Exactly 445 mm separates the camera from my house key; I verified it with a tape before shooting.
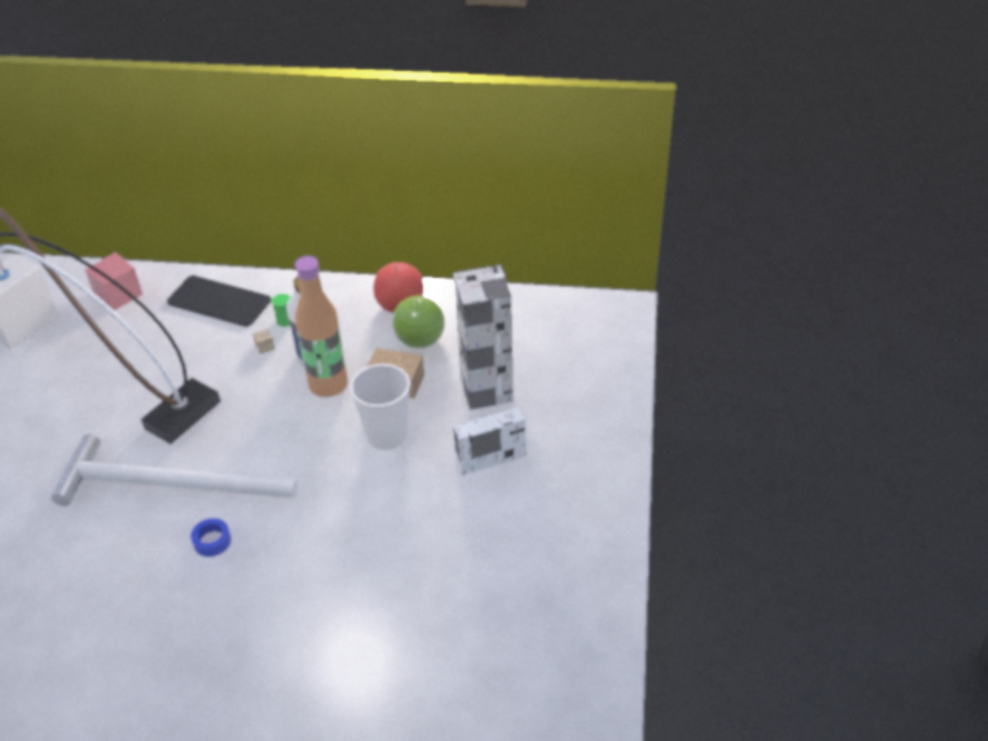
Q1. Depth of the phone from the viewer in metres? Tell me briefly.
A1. It's about 1.82 m away.

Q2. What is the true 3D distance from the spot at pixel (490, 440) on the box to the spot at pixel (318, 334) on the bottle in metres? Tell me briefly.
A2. 0.29 m or so.

